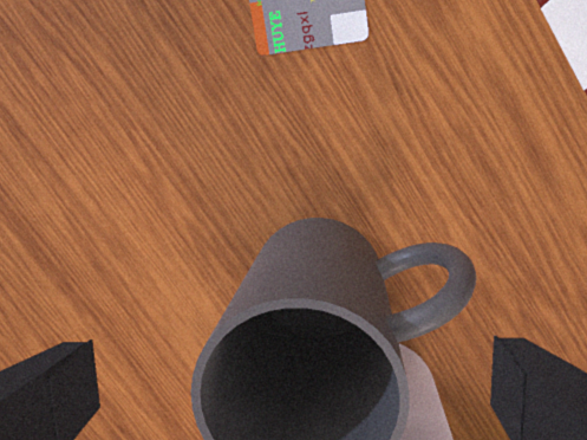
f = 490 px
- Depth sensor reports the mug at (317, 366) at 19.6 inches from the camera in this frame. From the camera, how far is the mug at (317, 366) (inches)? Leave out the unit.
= 19.6
